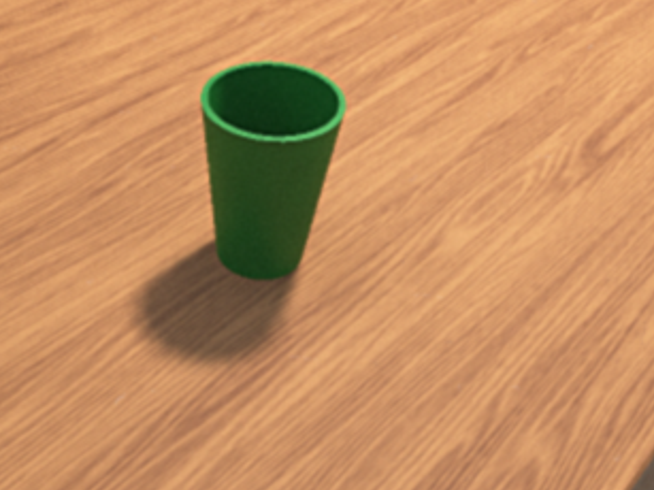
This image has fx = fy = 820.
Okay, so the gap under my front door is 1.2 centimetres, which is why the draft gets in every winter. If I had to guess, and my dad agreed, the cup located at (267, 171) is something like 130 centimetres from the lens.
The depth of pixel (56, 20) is 59.6 centimetres.
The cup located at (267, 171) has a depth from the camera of 36.4 centimetres.
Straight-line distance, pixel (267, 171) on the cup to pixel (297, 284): 7.9 centimetres.
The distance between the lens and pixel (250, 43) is 59.8 centimetres.
